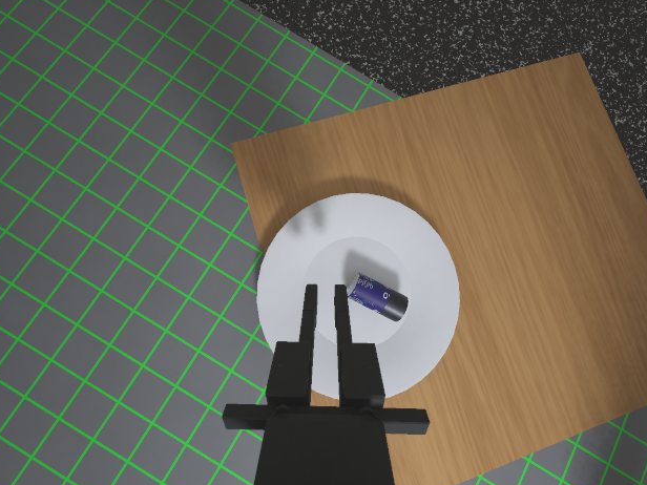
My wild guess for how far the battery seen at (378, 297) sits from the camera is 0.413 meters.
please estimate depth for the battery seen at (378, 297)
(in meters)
Roughly 0.214 meters.
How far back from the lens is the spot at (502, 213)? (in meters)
Roughly 0.264 meters.
